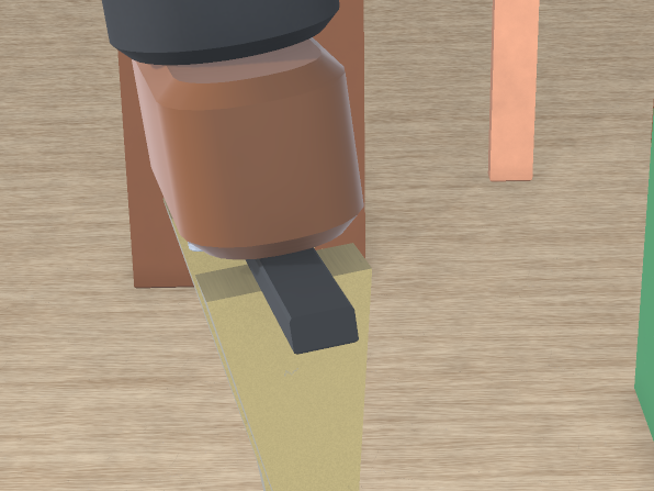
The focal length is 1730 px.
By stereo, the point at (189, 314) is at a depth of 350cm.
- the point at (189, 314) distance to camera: 350cm
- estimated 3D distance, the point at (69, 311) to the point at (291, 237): 321.5cm
